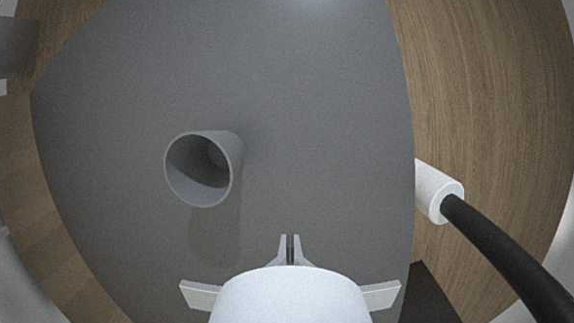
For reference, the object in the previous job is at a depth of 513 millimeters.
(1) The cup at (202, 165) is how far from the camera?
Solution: About 283 millimeters
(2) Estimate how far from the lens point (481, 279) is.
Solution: About 1347 millimeters
